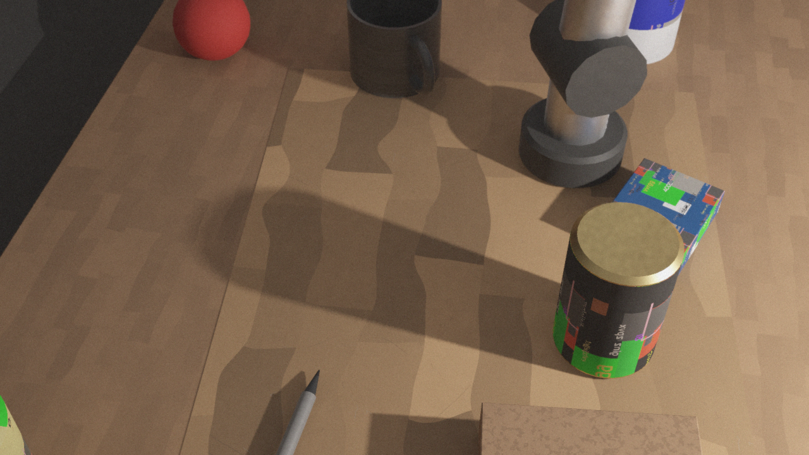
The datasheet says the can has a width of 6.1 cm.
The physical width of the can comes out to 6.1 cm.
